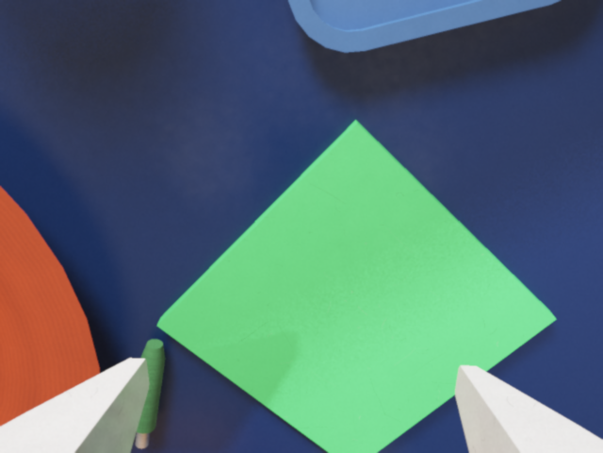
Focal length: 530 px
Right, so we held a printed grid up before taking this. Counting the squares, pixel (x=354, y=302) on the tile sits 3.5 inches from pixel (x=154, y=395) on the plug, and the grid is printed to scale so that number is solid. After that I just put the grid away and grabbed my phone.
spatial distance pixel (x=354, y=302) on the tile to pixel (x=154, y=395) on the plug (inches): 3.5
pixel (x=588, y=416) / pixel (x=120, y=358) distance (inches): 7.7
